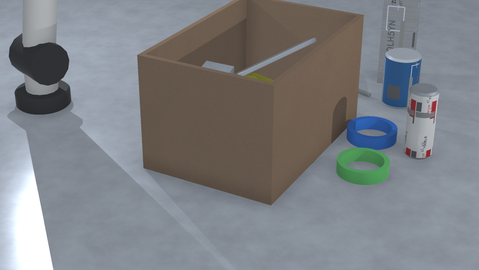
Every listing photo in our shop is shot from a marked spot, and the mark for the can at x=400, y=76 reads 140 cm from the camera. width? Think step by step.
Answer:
Distance ≈ 140.0 cm (from the question)
Edges: (383, 76), (419, 80)
Span in pixels = √((419 - 383)² + (80 - 76)²) = 36 px
Focal length ≈ 850 px
Physical span = distance · span in pixels / focal length = 140.0 · 36 / 850 = 5.9 cm
